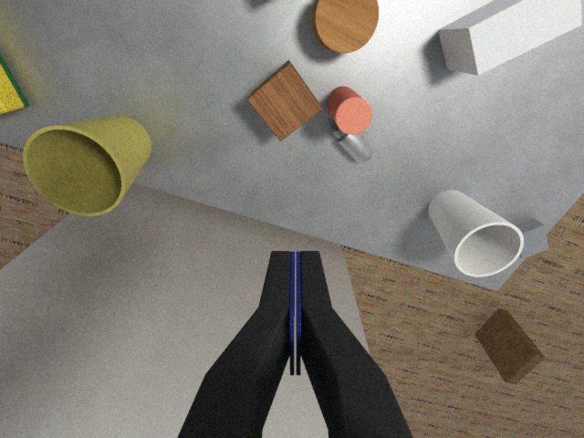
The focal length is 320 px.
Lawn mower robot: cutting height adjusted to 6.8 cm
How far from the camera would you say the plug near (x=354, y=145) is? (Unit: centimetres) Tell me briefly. Approximately 33.5 centimeters.
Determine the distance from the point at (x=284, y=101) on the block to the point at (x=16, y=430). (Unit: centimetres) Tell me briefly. Around 55.6 centimeters, point to point.
